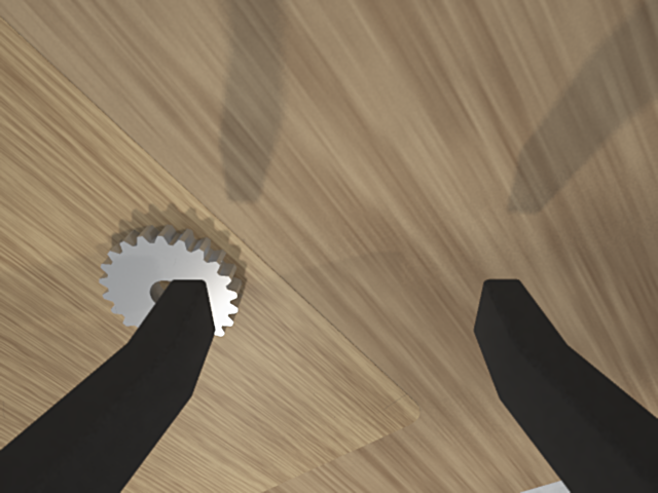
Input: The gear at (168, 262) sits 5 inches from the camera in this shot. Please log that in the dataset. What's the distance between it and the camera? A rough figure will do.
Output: 5 inches
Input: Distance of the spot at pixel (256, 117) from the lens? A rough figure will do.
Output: roughly 4 inches
